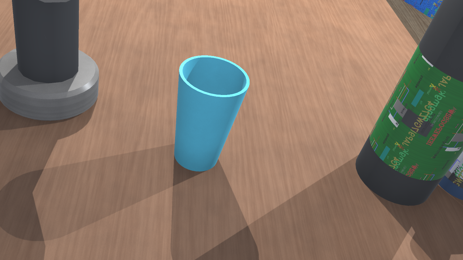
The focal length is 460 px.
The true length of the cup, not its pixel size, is 113 millimeters.
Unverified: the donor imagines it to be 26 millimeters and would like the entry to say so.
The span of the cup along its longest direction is 113 millimeters.
